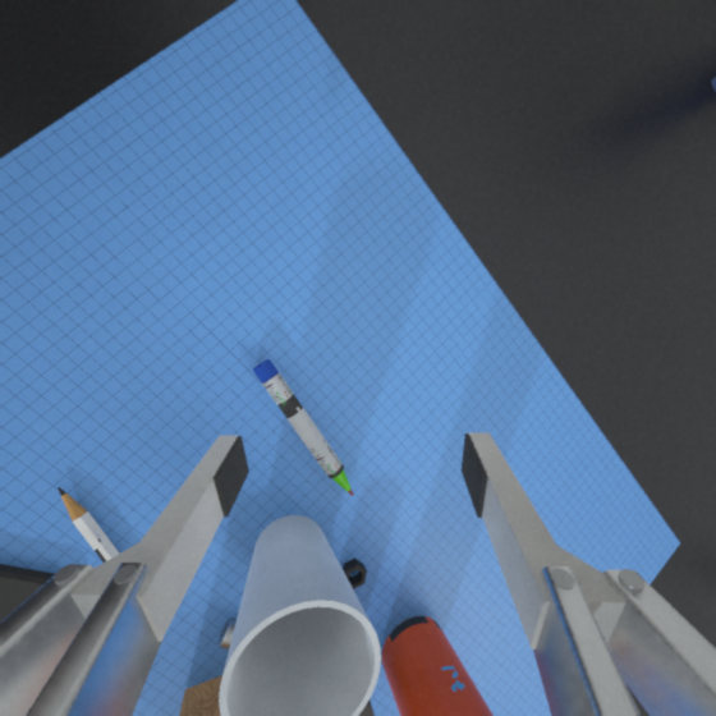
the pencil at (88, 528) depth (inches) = 7.6
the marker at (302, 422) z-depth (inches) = 8.6
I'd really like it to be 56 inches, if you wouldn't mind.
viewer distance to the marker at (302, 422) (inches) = 8.6
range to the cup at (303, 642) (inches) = 7.6
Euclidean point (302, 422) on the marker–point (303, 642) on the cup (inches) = 4.9
